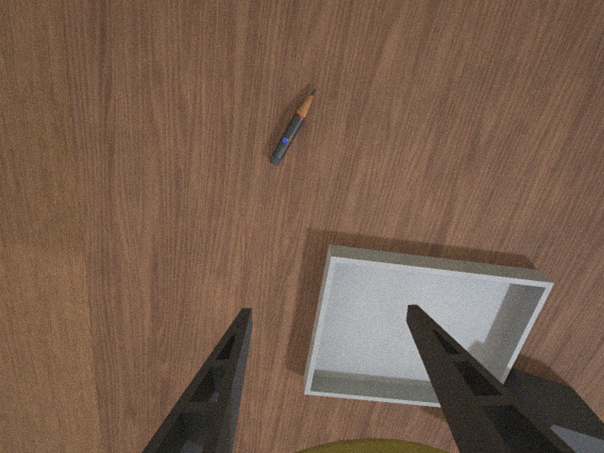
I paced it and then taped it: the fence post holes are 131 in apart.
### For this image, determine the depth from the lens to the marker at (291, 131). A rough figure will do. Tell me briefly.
Maybe 15 in.

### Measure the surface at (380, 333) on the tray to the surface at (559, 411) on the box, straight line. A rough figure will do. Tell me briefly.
Roughly 11 in.

